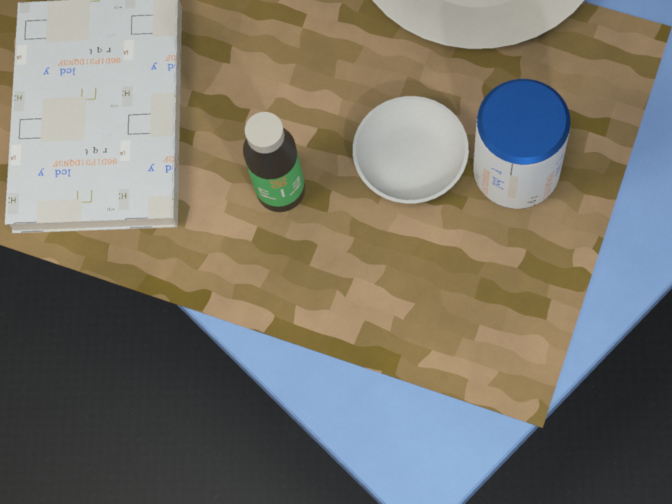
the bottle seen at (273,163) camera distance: 1.148 metres
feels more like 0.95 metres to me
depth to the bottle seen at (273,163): 1.148 metres
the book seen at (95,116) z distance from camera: 1.258 metres
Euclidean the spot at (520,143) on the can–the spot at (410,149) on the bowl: 0.143 metres
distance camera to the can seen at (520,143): 1.132 metres
